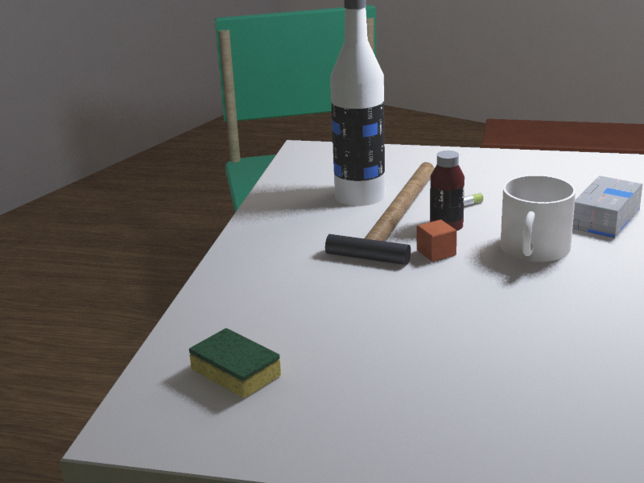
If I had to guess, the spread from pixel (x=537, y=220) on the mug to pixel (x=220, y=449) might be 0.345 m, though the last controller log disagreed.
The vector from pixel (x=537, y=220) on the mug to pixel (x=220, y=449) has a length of 0.52 m.
